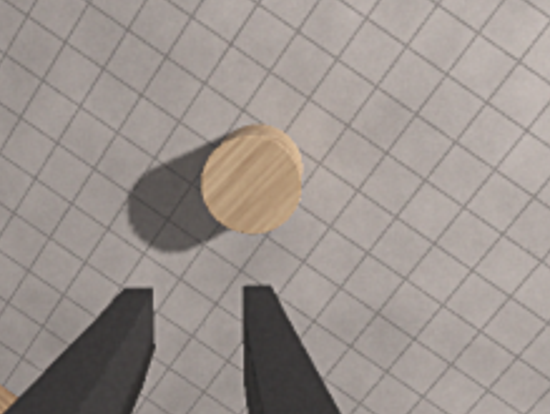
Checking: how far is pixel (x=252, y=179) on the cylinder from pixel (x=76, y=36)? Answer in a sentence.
The distance is about 124 mm.
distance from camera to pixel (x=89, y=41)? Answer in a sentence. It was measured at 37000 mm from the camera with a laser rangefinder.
37000 mm can't be right. It looks like about 298 mm.
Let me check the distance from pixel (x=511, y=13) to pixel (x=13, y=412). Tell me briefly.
Roughly 281 mm in a straight line.
